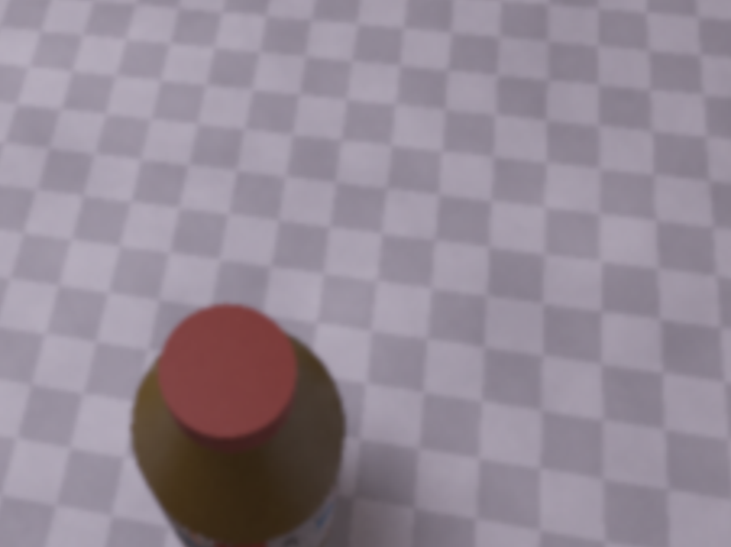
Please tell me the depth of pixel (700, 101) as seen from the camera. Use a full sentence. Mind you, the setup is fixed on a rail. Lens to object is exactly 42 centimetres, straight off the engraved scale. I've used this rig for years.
Pixel (700, 101) has a depth from the camera of 42 centimetres.

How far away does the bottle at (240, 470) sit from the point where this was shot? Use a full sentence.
The camera sees the bottle at (240, 470) at a depth of 22.8 centimetres.

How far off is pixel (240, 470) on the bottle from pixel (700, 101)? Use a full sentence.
As the crow flies, pixel (240, 470) on the bottle to pixel (700, 101) is 27.6 centimetres.

